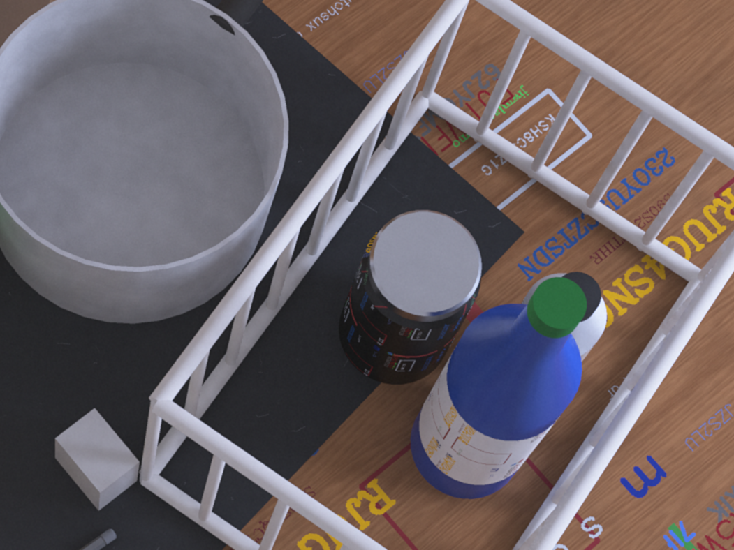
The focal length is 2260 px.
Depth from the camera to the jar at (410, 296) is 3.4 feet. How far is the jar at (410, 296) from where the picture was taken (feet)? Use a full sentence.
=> The camera sees the jar at (410, 296) at a depth of 3.4 feet.
